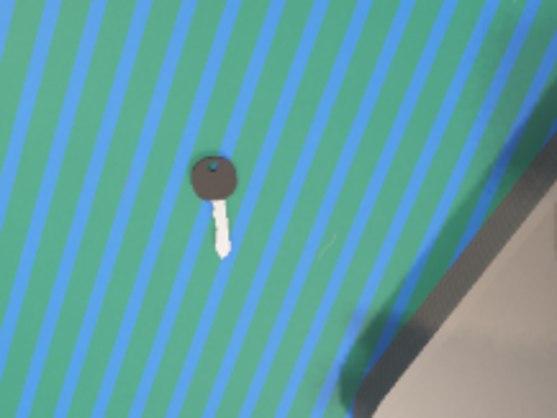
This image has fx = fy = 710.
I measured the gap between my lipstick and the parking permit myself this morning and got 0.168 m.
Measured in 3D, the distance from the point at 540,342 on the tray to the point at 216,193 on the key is 0.165 m.
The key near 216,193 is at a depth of 0.285 m.
